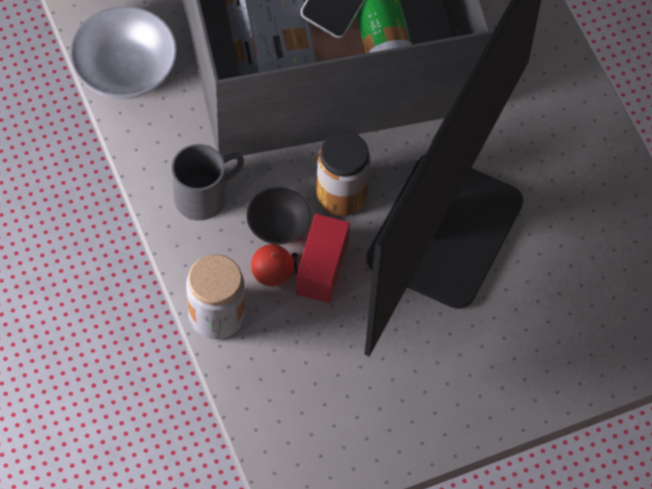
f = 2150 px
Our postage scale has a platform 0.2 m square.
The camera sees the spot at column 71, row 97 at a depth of 4.12 m.
